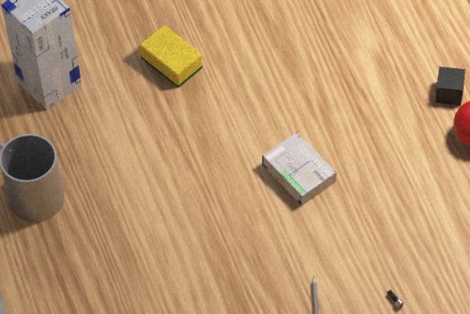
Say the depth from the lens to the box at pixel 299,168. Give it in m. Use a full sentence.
The box at pixel 299,168 is at a depth of 2.63 m.
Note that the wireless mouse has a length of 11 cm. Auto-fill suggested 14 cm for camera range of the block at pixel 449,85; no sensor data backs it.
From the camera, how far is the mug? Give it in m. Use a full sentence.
The depth of the mug is 2.62 m.
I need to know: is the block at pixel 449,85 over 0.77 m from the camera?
yes
